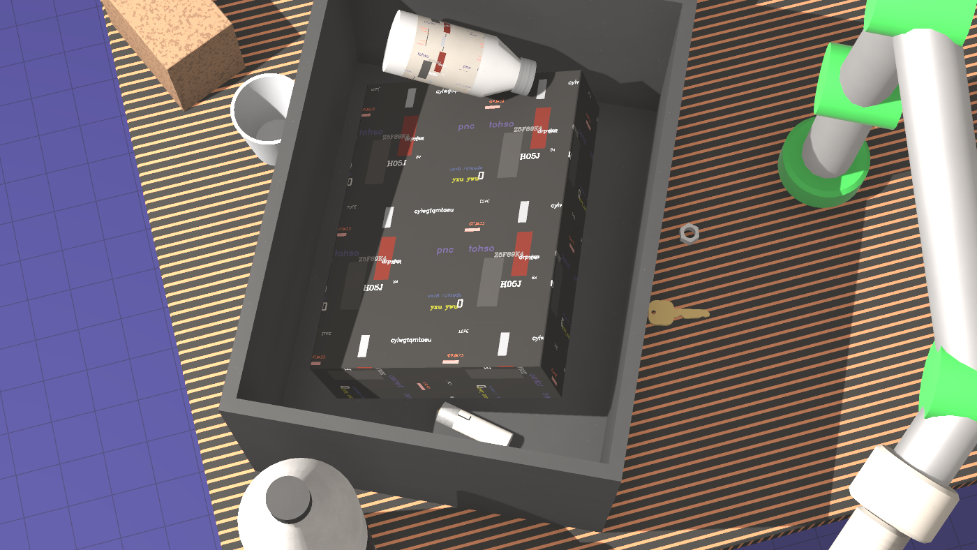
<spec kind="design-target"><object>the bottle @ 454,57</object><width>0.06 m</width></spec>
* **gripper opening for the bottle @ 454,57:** 0.05 m
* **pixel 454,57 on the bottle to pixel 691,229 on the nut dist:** 0.29 m
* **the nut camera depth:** 1.56 m
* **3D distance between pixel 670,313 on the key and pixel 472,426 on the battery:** 0.2 m
